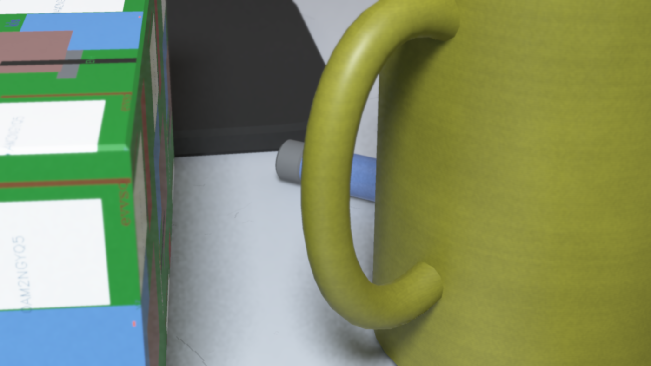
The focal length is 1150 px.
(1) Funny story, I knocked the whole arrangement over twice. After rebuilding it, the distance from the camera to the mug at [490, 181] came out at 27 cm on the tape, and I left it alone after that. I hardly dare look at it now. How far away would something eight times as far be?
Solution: 216 cm
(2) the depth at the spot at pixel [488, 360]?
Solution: ~29.1 cm
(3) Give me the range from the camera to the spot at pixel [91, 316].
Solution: ~22.6 cm
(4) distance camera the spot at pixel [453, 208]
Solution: ~27.9 cm
